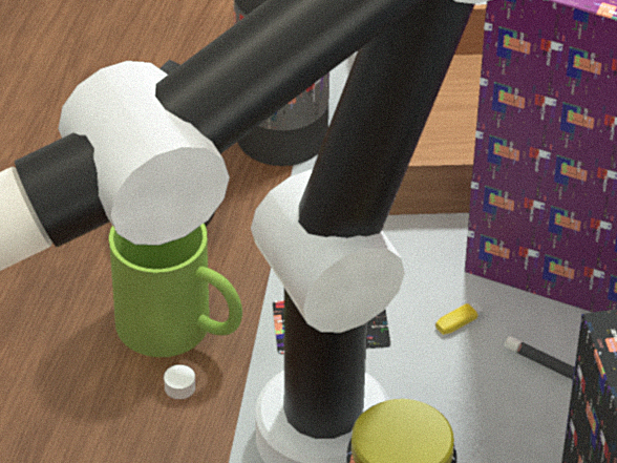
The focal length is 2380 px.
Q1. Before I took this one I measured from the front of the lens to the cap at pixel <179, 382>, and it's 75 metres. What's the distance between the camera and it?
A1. Roughly 1.75 metres. The 75 metres figure must have the wrong number or unit.

